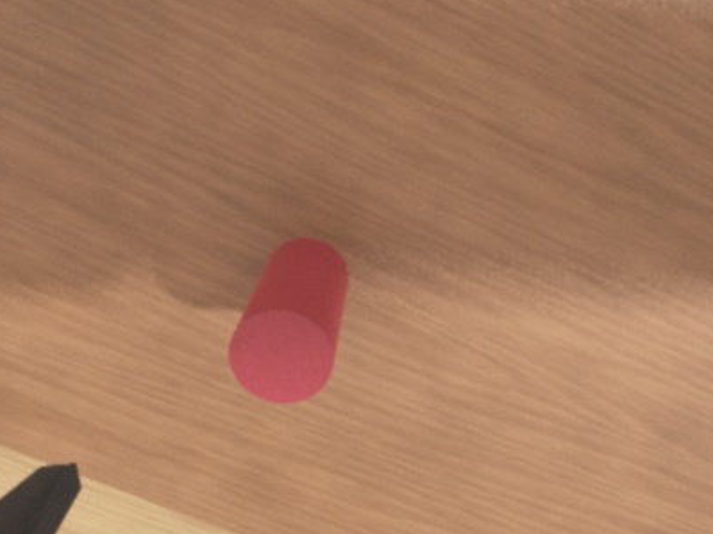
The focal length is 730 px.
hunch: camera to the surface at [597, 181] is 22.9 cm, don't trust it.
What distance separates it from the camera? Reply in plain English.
The depth is 19.9 cm.
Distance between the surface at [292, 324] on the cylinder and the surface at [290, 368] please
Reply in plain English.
The distance is about 1.2 cm.
